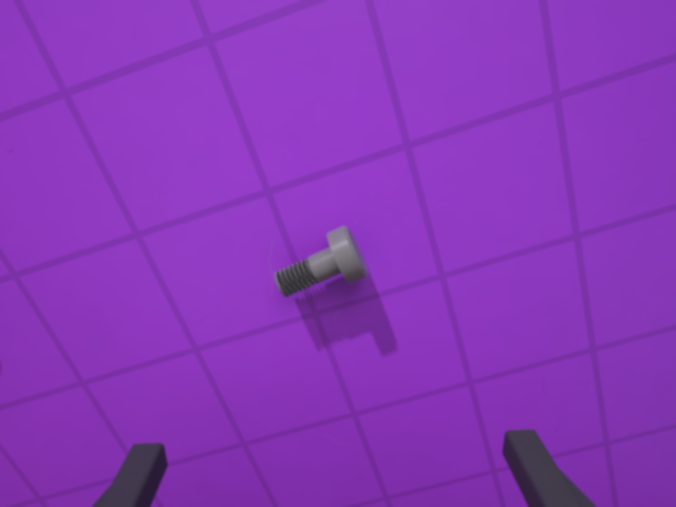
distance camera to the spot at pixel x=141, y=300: 193 millimeters.
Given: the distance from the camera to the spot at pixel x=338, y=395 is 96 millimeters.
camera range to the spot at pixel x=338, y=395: 96 millimeters.
